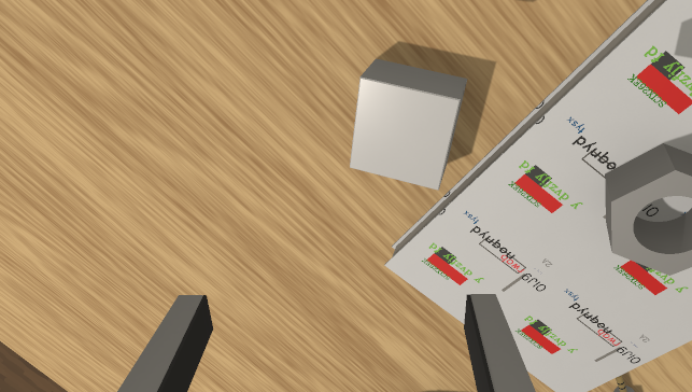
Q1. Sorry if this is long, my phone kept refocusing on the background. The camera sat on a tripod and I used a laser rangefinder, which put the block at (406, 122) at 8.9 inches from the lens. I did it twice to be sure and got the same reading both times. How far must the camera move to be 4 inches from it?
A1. 4.9 inches

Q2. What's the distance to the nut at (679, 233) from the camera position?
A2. Around 8.3 inches

